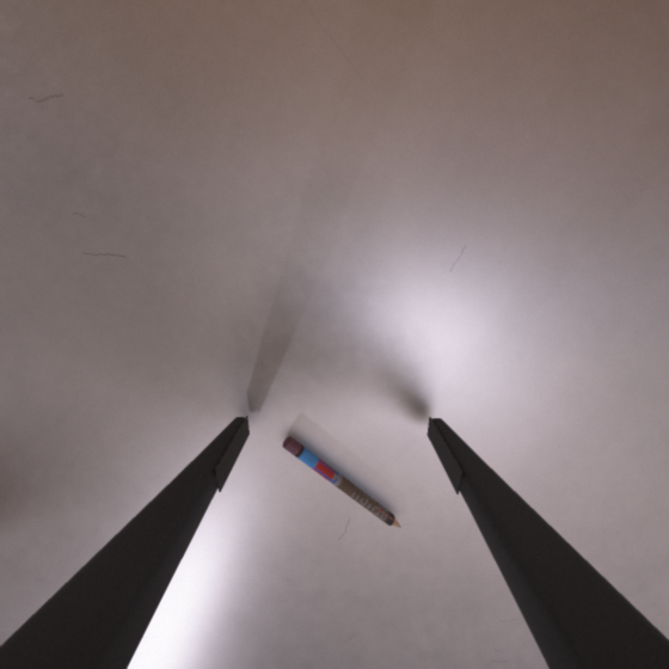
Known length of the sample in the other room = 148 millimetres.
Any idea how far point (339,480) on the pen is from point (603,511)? Straight line: 187 millimetres.
